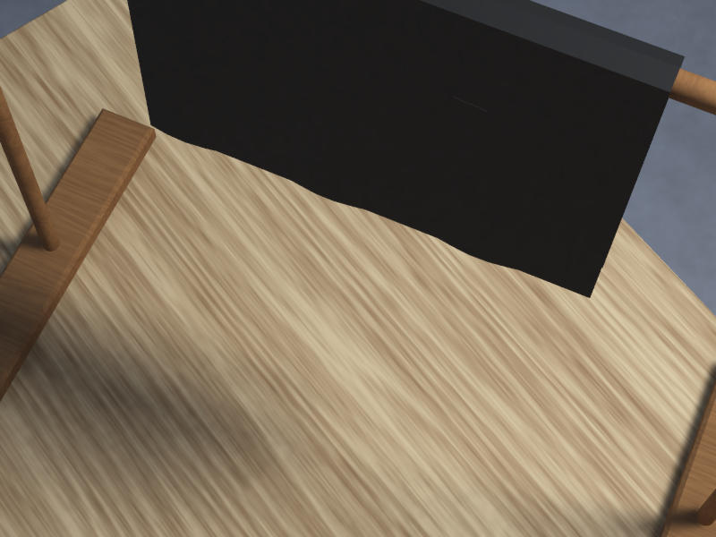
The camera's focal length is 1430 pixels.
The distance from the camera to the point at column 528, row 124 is 42 cm.
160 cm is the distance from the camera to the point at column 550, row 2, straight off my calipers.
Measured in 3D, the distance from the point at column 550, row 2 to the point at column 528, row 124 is 126 cm.
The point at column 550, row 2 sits 160 cm from the camera.
